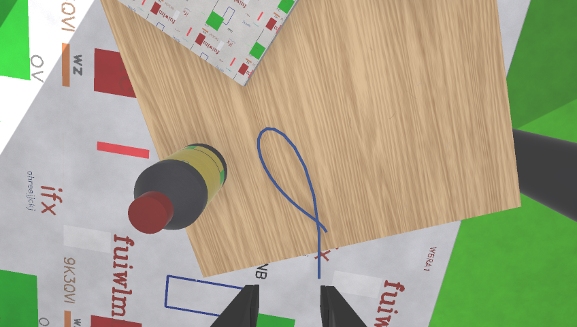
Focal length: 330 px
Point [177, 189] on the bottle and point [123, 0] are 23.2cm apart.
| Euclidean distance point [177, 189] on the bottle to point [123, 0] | 23.2cm. |
